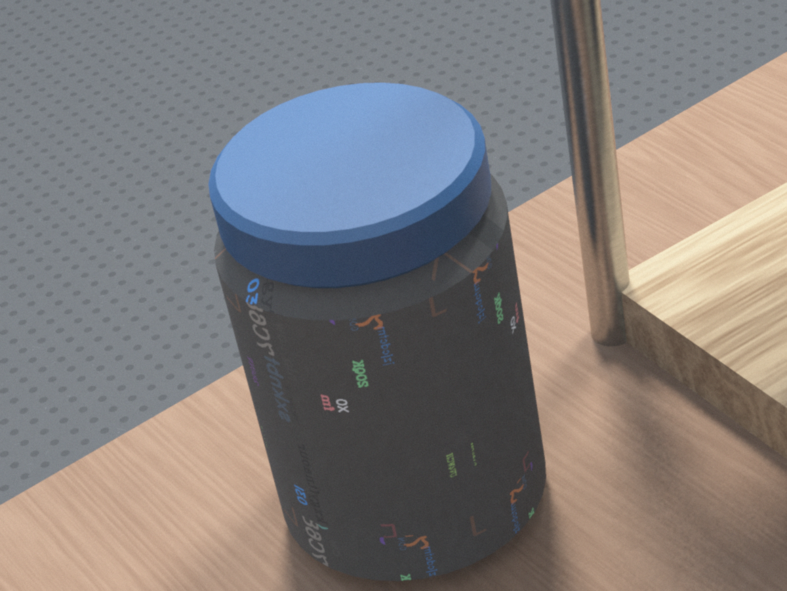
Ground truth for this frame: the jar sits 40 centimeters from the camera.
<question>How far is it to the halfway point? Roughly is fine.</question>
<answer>That would be 20 centimeters.</answer>
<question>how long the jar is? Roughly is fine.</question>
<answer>12 centimeters.</answer>
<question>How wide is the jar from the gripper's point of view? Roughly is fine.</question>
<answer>7 centimeters</answer>
